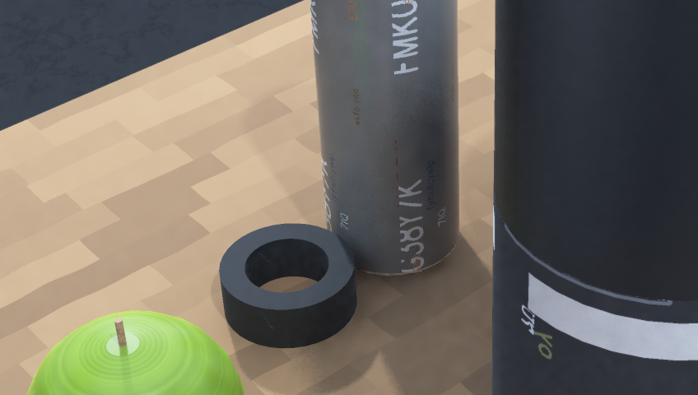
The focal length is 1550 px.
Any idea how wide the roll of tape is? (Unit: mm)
50mm
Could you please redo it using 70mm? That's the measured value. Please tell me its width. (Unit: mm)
70mm wide.
